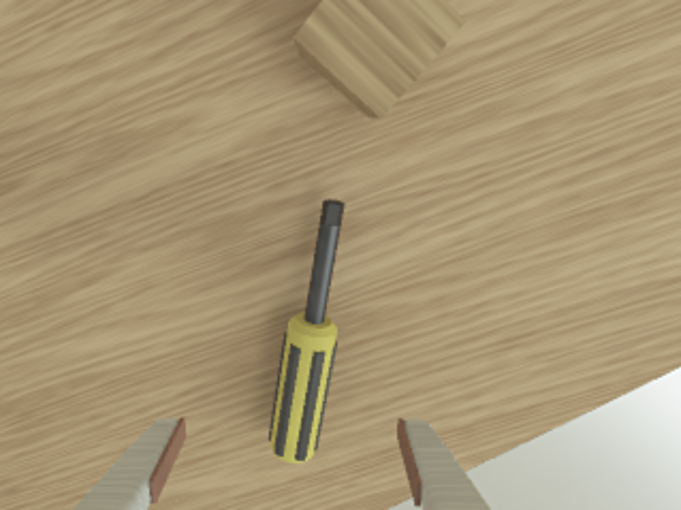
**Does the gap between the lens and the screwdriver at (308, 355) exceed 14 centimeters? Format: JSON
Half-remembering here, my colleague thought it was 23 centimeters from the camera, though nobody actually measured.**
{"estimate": true}

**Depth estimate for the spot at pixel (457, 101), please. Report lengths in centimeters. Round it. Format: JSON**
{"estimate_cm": 20}

